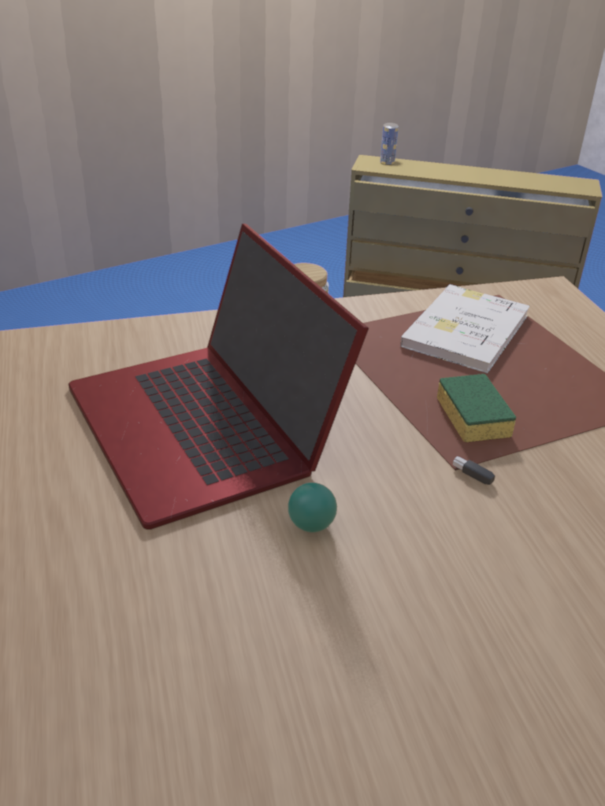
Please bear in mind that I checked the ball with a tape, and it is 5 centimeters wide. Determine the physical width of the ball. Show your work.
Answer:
Actual span ≈ 5.0 cm (as stated)
So the width is 5.0 cm.
